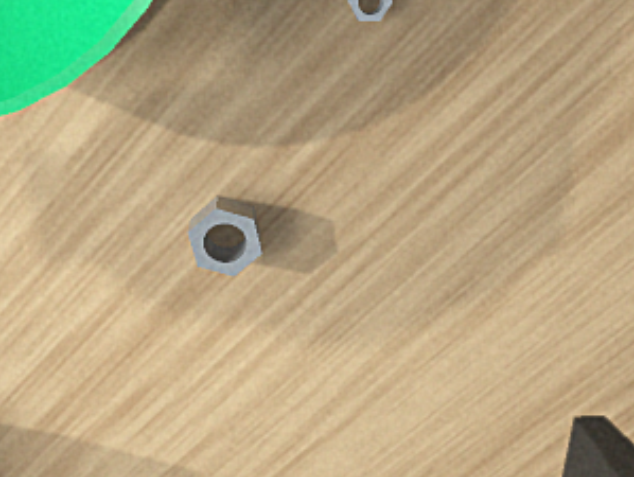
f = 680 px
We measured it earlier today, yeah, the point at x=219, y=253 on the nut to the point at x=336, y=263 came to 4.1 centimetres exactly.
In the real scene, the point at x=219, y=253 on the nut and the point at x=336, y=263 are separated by 4.1 centimetres, point to point.
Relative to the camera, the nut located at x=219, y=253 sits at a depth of 22.7 centimetres.
